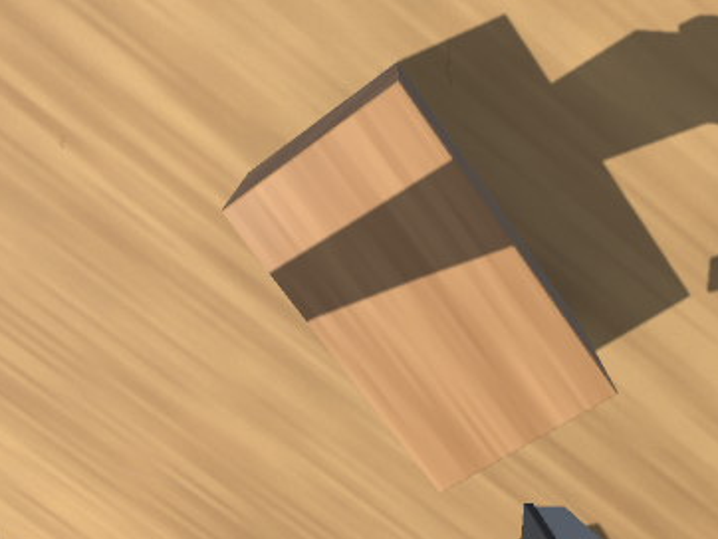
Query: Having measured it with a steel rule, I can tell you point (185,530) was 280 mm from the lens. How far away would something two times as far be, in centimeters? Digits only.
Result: 56
